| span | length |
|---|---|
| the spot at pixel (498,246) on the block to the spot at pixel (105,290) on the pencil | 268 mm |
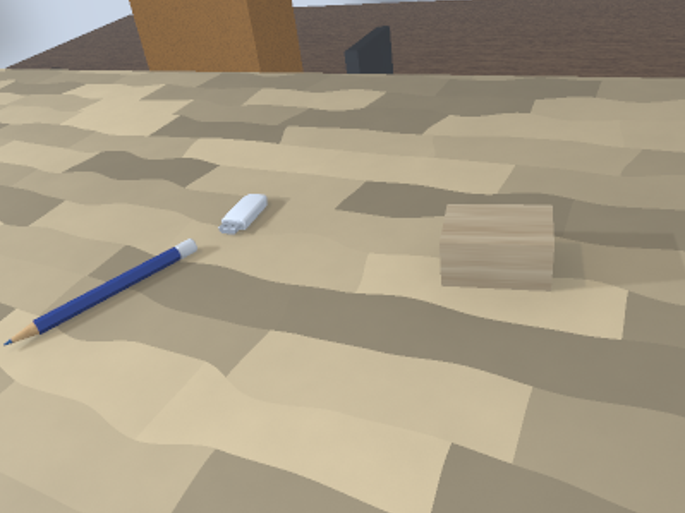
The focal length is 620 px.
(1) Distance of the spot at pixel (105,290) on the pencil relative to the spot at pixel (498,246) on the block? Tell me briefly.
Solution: That's given as 268 mm.
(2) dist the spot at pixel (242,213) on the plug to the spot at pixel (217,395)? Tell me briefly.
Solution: 188 mm
